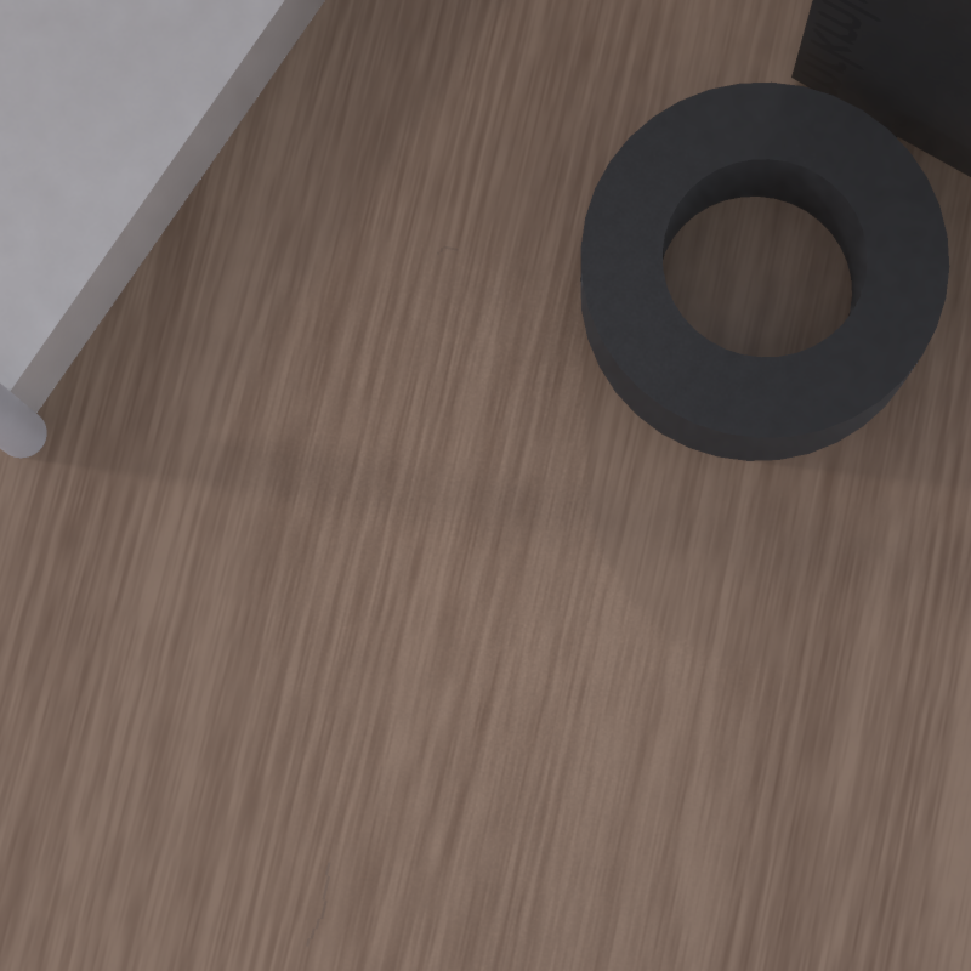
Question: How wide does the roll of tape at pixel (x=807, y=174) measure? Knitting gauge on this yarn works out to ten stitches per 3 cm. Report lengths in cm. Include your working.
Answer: Distance ≈ 33.2 cm
Endpoints: (580, 271), (948, 271)
Apparent span = 948 - 580 = 368 px
Focal length ≈ 2130 px
Physical span = distance · apparent span / focal length = 33.2 · 368 / 2130 = 5.7 cm
